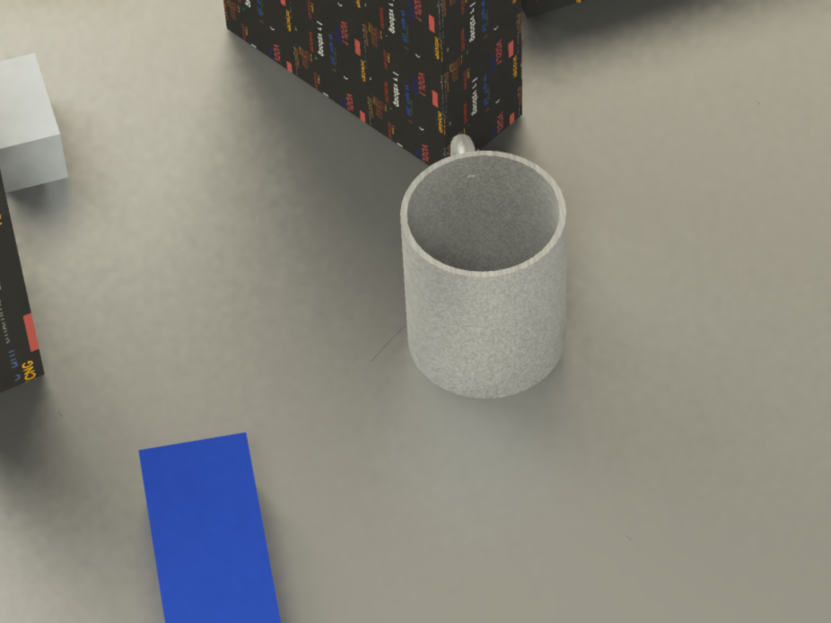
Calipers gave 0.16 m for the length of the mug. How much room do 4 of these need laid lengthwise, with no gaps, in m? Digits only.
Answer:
0.64
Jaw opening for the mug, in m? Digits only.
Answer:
0.1
